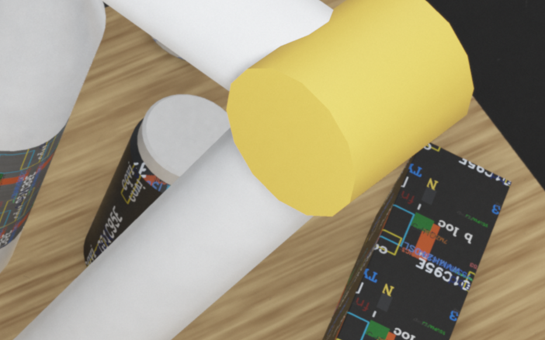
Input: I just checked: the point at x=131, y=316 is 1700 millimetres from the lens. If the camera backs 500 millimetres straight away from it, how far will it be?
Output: That would be 2200 millimetres.
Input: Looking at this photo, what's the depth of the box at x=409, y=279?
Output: The camera is 2342 millimetres from the box at x=409, y=279.
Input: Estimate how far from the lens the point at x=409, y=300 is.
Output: It's 2330 millimetres away.
